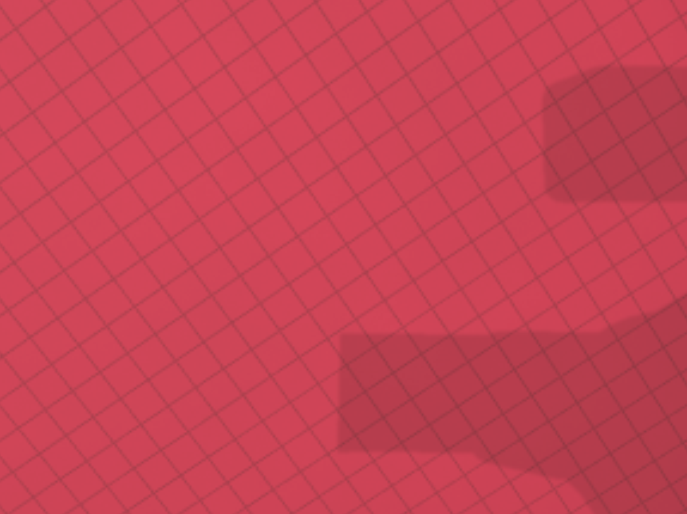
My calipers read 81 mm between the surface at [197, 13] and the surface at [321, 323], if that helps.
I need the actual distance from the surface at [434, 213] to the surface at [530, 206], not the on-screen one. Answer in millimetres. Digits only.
24

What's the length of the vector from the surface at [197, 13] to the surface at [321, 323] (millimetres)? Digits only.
81

